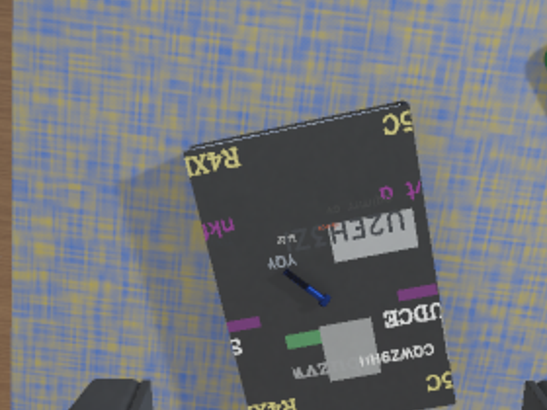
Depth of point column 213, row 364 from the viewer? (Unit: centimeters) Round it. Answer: 46
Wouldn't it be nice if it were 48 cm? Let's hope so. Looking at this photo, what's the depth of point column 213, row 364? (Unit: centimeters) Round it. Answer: 46
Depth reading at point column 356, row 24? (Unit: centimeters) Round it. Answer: 41
